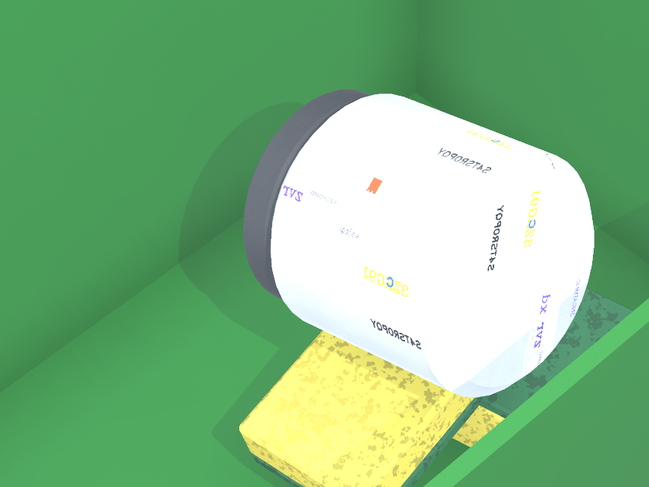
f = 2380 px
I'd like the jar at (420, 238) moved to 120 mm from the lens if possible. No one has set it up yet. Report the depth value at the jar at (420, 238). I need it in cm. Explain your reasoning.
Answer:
Actual size ≈ 8.7 cm
Opposite edges: (366, 351), (468, 122)
Size in the image = sqrt((468 - 366)^2 + (351 - 122)^2) = 251 px
Depth = focal length * actual size / size in the image = 2380 * 8.7 / 251 = 82.5 cm
